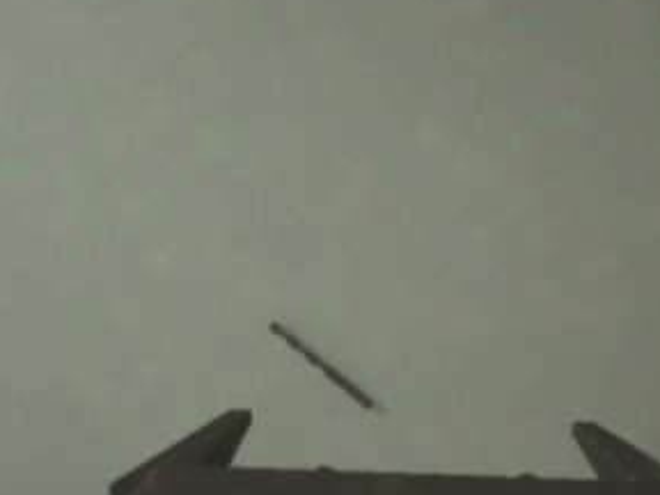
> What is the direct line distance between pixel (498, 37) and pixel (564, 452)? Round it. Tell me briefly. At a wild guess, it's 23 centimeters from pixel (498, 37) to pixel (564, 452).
Straight line: 19 centimeters.
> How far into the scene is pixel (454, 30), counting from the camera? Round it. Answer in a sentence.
I'd estimate 23 centimeters.
